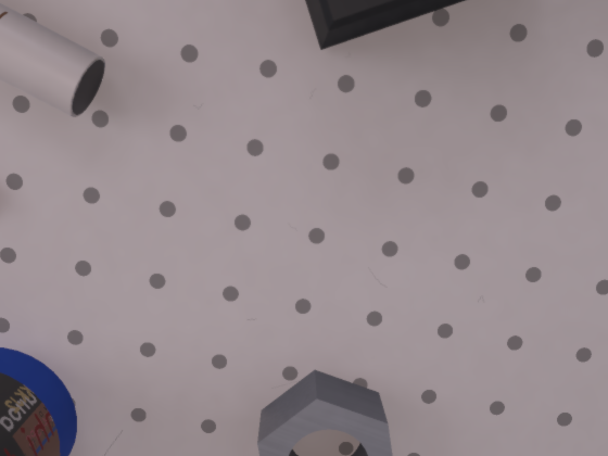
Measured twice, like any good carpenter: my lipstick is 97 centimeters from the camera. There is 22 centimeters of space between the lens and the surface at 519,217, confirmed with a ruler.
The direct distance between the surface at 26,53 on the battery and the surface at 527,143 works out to 16.7 centimeters.
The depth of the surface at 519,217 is 22 centimeters.
